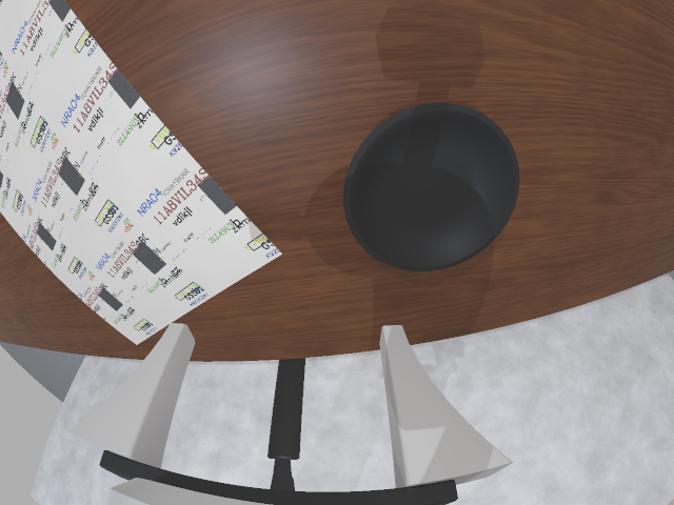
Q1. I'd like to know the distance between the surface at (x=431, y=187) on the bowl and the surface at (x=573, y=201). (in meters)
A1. 0.111

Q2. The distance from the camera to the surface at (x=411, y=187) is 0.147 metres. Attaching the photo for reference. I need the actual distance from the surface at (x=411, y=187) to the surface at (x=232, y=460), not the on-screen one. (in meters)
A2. 0.549

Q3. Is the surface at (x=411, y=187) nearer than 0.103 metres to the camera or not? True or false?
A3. False

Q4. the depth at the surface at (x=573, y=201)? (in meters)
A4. 0.153

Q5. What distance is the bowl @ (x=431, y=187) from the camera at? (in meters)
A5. 0.147

